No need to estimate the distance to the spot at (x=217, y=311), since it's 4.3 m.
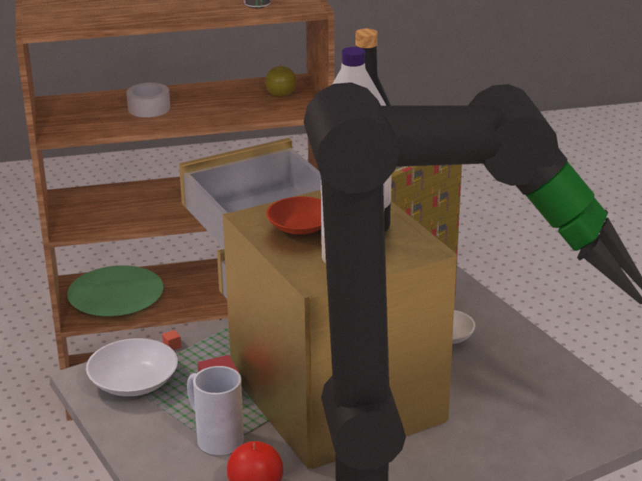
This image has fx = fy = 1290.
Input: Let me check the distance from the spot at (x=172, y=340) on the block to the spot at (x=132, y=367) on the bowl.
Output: Roughly 0.11 m.
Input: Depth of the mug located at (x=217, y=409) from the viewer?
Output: Roughly 2.37 m.
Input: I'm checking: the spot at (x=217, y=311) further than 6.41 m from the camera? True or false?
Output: False.
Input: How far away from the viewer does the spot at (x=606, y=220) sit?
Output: Roughly 2.11 m.
